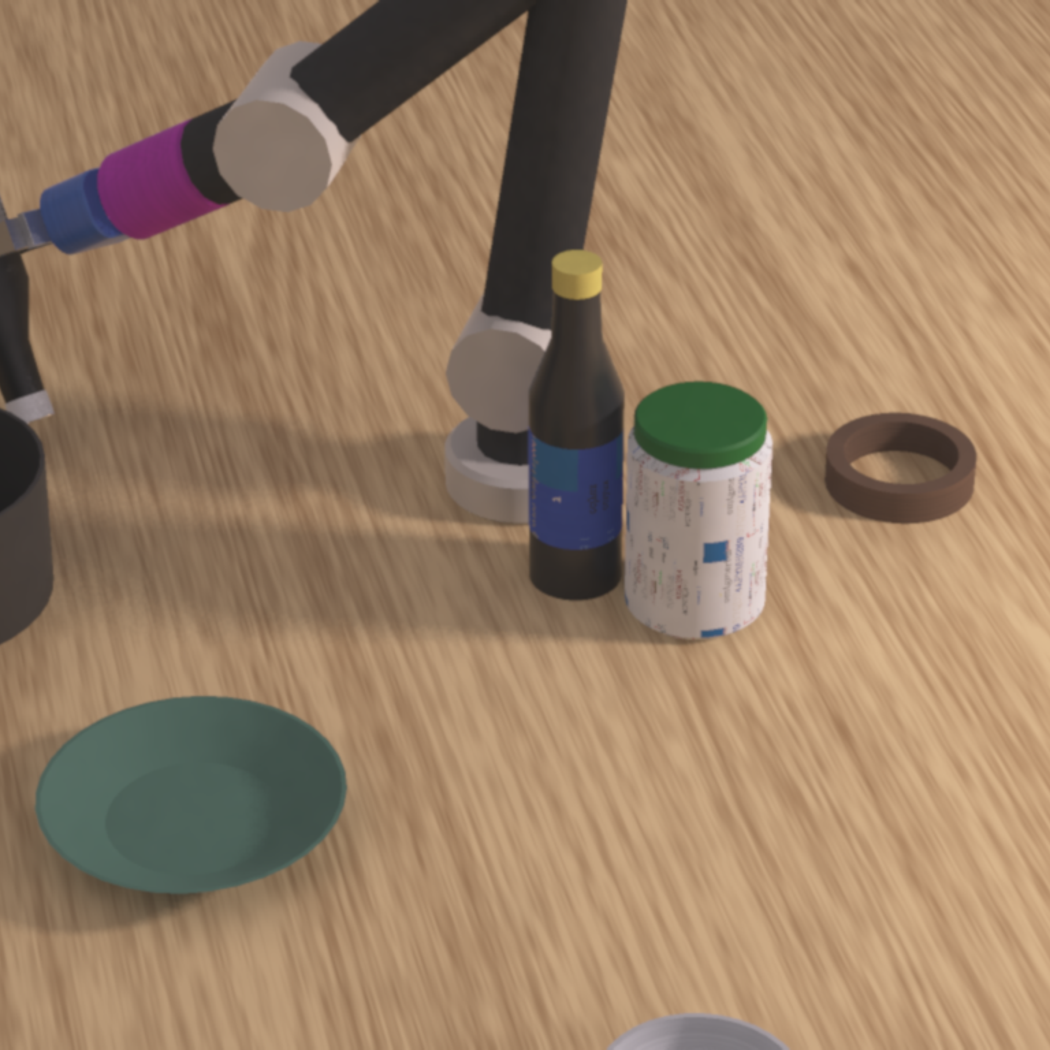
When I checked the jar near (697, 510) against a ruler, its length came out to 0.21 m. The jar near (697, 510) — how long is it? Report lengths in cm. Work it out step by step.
Real span = 21.0 cm, as given
There's nothing to calculate: the length is 21.0 cm.
